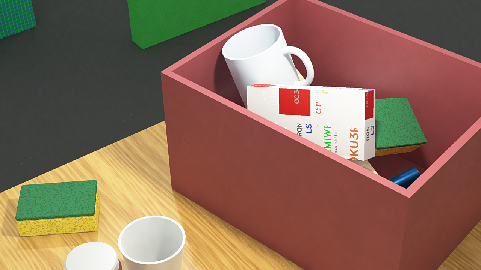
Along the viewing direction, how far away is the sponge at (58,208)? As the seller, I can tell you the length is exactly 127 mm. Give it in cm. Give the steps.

Actual size = 12.7 cm (your figure)
Opposite edges: (16, 211), (99, 205)
Size in pixels = sqrt((99 - 16)^2 + (211 - 205)^2) = 83 px
Focal length: about 800 px
Depth = focal length * actual size / size in pixels = 800 * 12.7 / 83 = 122.4 cm
